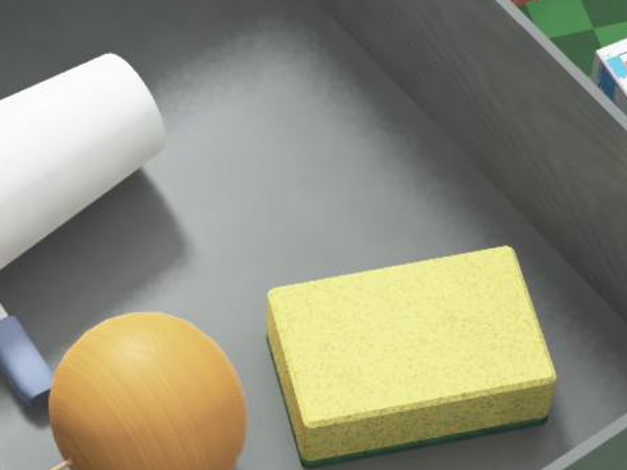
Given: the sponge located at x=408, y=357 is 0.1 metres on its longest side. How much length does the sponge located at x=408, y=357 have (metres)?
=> The stated value is 0.1 metres.
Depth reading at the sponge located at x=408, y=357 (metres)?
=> The depth is 1.1 metres.
